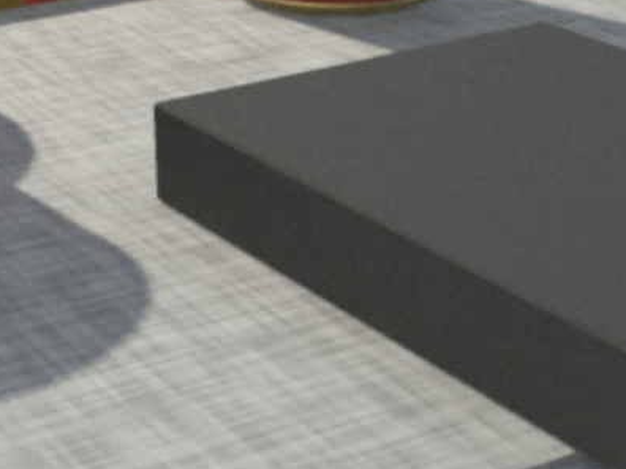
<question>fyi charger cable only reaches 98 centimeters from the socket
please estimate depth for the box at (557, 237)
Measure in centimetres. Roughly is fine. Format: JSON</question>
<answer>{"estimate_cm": 33}</answer>
